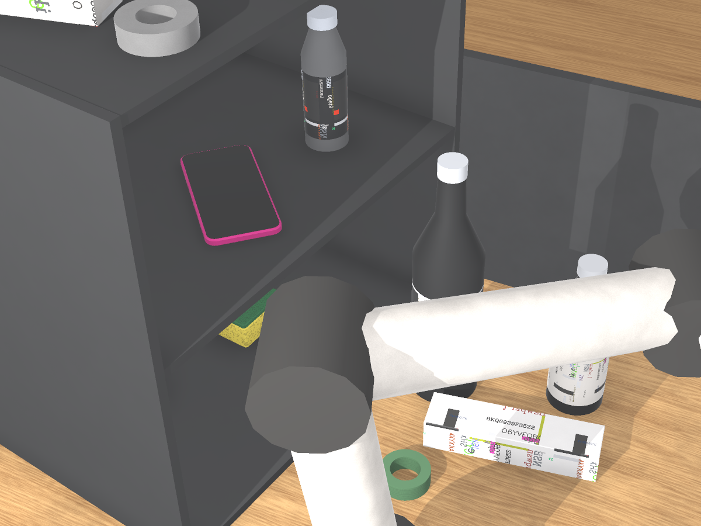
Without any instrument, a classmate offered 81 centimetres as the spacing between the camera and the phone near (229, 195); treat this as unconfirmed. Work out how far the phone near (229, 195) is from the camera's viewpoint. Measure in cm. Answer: About 113.6 centimetres.
